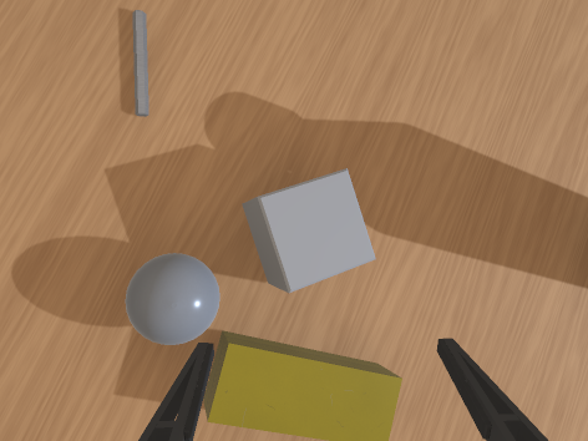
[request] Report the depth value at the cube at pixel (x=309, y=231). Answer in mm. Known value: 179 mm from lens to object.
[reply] 179 mm
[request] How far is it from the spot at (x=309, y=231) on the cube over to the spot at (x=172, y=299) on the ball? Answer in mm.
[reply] 61 mm
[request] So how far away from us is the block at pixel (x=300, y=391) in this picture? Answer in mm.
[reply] 191 mm
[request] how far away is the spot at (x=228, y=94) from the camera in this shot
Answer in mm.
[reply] 214 mm
